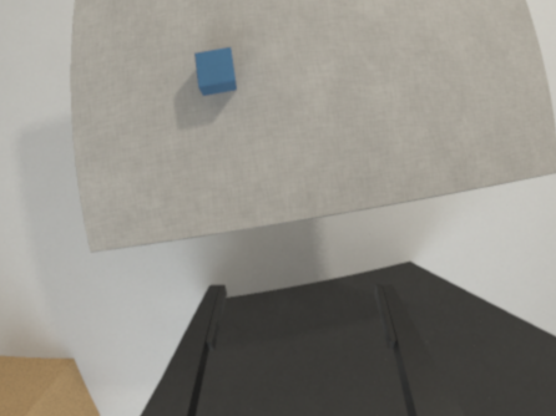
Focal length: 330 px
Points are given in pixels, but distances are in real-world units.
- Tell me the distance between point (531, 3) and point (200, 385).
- That's roughly 198.6 cm.
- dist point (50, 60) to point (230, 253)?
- I get 100.1 cm.
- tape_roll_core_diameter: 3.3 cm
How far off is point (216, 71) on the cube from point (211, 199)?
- Approximately 14.2 cm.
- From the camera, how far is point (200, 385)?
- The depth is 9.7 cm.
